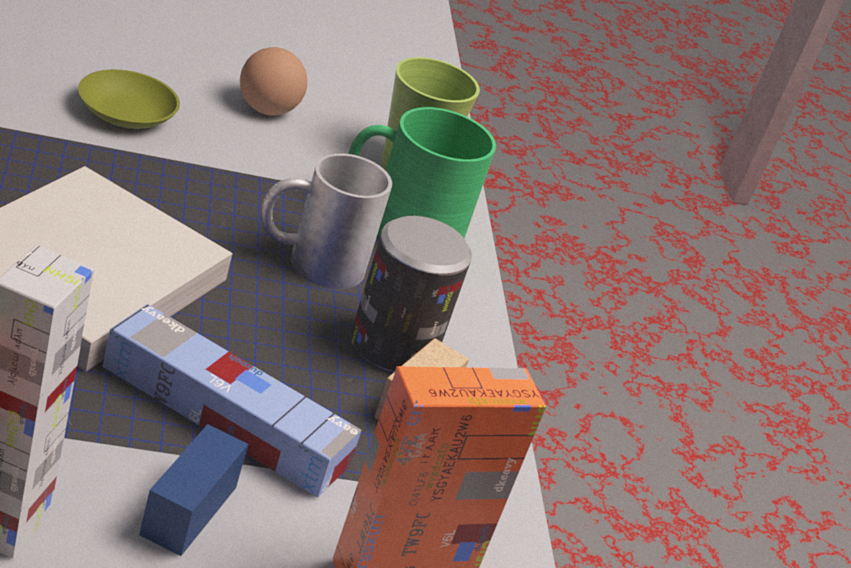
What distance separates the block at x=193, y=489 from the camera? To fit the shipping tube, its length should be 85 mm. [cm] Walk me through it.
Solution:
Physical size: about 9.0 cm
Opposite edges: (150, 541), (233, 438)
Size in pixels = sqrt((233 - 150)^2 + (541 - 438)^2) = 132 px
Focal length: about 1500 px
Distance = focal length * physical size / size in pixels = 1500 * 9.0 / 132 = 102.3 cm
